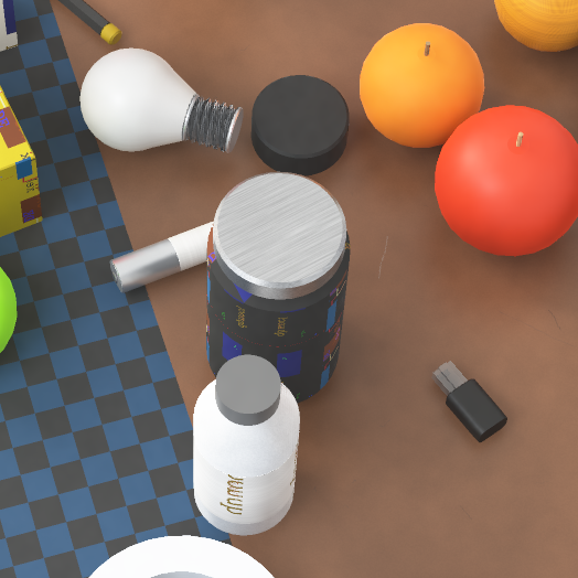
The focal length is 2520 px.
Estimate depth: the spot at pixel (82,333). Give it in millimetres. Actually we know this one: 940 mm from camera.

940

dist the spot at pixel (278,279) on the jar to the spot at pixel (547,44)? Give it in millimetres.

196

